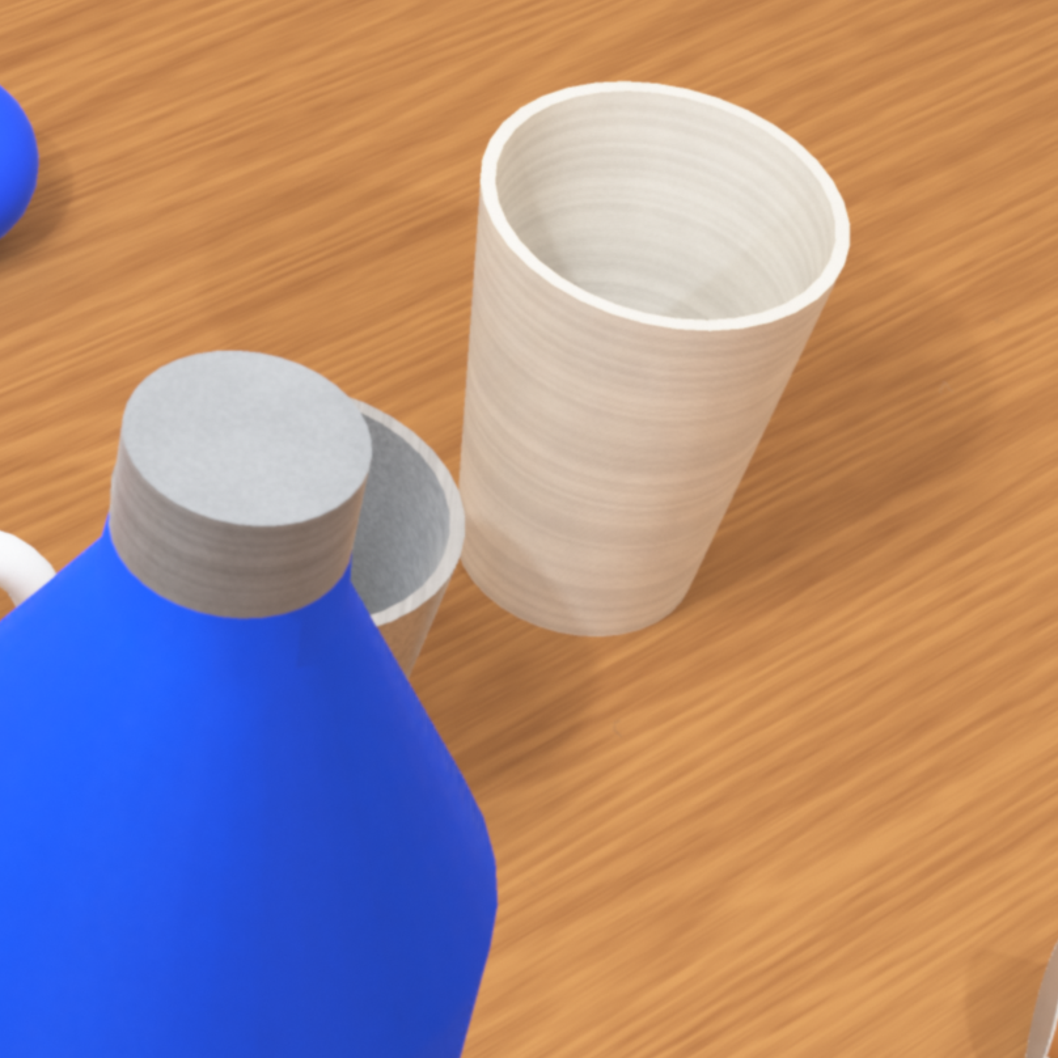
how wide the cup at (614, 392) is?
Somewhere near 2.8in.
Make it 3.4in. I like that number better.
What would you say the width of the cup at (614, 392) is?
Approximately 2.8in.
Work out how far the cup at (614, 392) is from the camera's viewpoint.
Depth: 32.7in.
